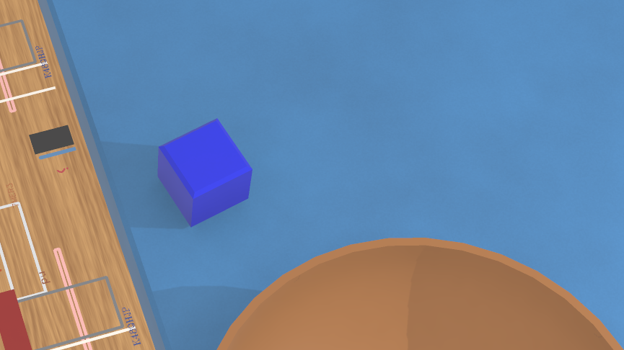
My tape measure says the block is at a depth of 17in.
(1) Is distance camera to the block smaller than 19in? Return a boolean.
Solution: True
